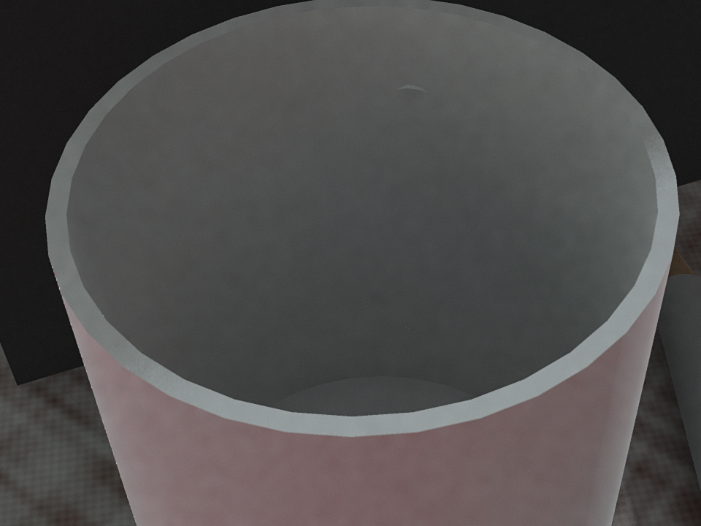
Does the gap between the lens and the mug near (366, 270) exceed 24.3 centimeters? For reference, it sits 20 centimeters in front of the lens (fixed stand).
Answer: no
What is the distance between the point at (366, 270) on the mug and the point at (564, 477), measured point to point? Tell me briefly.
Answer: 7.4 centimeters
